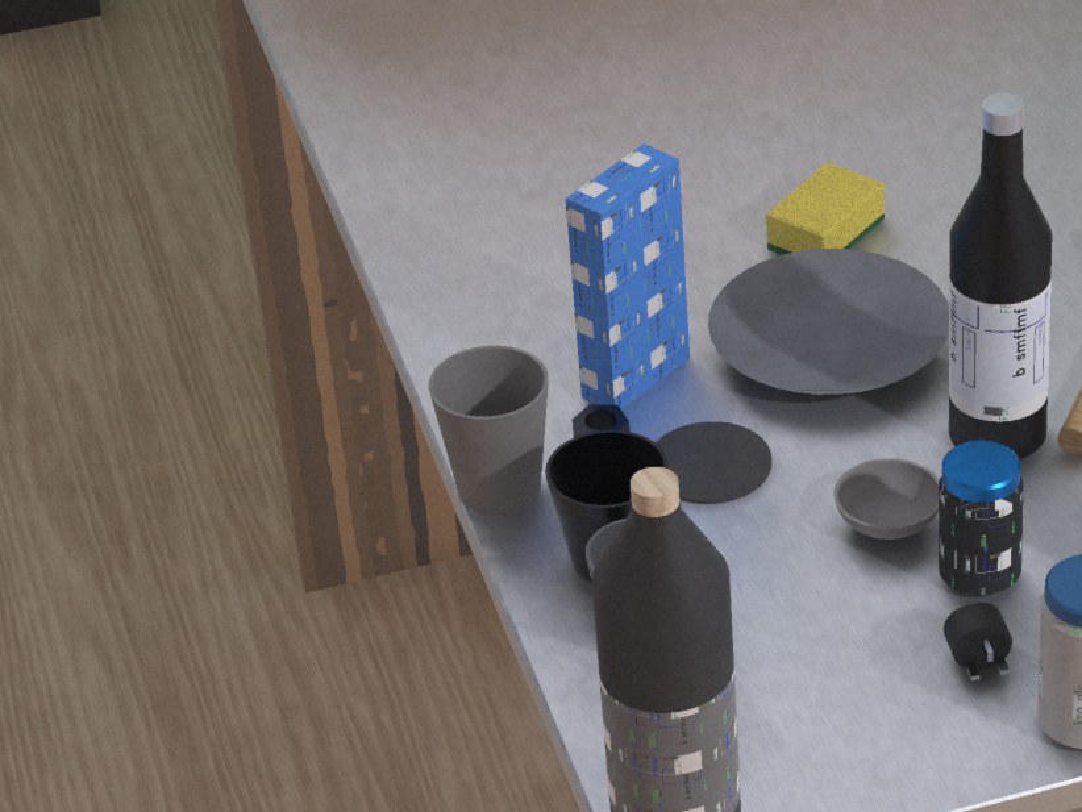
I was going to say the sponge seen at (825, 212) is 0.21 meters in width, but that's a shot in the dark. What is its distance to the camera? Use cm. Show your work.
Real size ~ 6.7 cm
Edges: (800, 186), (851, 246)
Size in the image = sqrt((851 - 800)**2 + (246 - 186)**2) = 79 px
Focal length ~ 3480 px
Distance = focal length * real size / size in the image = 3480 * 6.7 / 79 = 295.1 cm
